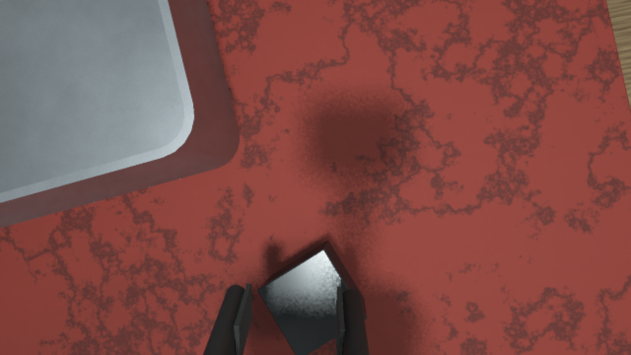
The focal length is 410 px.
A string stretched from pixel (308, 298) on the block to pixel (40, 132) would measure 7.1 inches.
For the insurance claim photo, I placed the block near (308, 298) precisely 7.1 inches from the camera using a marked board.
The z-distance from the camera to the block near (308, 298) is 7.1 inches.
